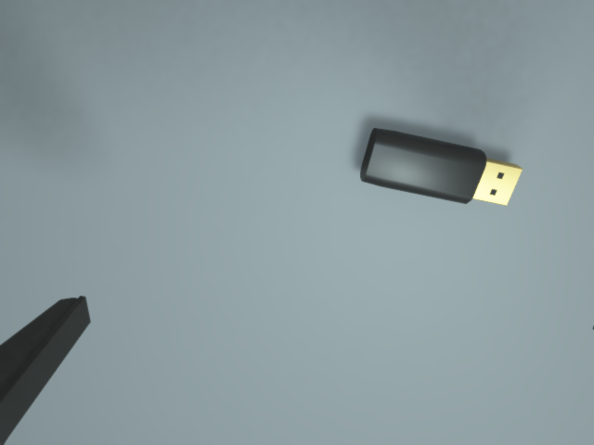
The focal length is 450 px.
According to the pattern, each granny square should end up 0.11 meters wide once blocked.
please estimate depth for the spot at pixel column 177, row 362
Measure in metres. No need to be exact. 0.17 meters
